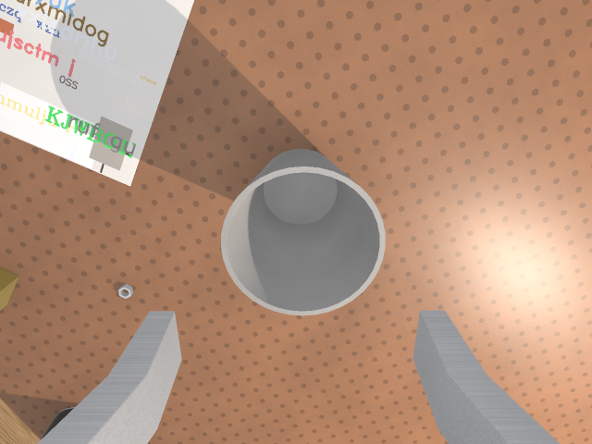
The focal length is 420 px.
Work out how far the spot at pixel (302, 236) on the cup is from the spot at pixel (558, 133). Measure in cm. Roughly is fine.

20 cm

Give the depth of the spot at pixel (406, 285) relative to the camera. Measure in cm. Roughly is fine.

35 cm

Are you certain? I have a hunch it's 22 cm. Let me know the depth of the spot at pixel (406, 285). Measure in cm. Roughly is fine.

35 cm

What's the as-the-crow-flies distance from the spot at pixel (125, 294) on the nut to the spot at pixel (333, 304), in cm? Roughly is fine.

20 cm

